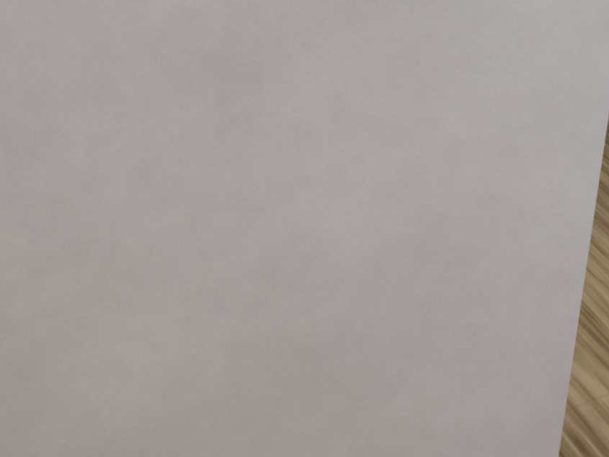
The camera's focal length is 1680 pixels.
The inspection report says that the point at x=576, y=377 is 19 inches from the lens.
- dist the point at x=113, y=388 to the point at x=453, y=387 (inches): 3.2
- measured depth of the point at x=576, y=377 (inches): 19
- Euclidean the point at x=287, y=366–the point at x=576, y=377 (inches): 4.5
